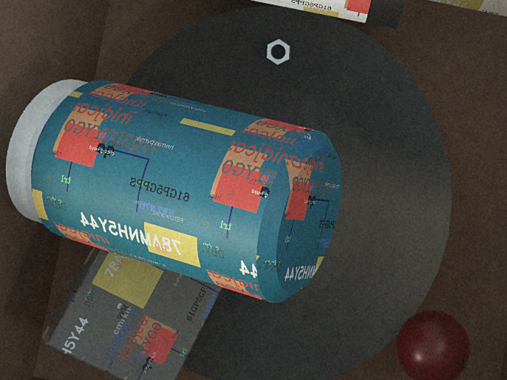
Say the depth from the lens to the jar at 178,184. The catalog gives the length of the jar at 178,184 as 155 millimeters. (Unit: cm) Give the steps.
Physical size ≈ 15.5 cm, as given
Edge pixels: (9, 145), (334, 226)
Size in pixels = √((334 − 9)² + (226 − 145)²) = 335 px
Focal length ≈ 860 px
Distance = focal length × physical size / size in pixels = 860 × 15.5 / 335 = 39.8 cm
